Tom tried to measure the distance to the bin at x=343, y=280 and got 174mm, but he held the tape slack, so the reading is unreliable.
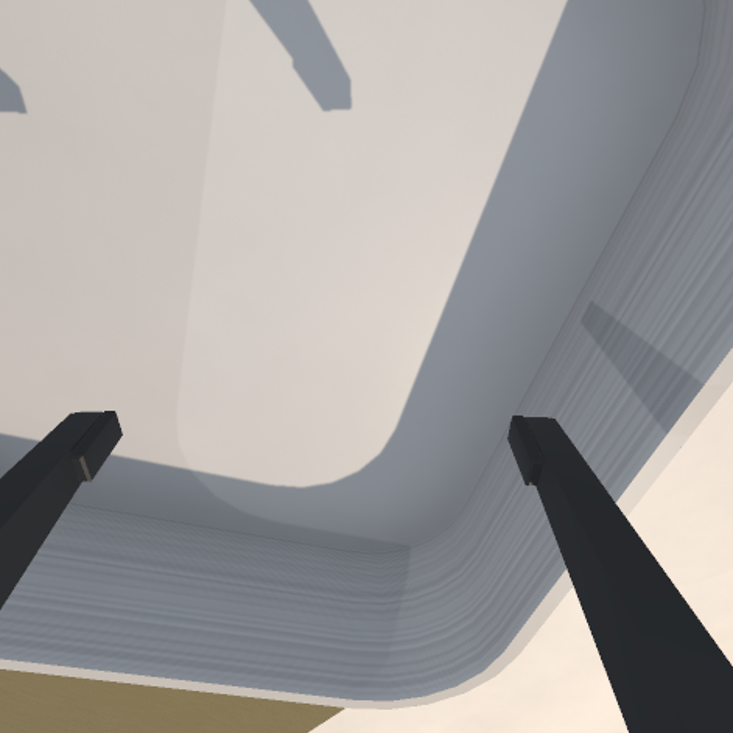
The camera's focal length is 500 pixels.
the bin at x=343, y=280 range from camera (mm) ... 179
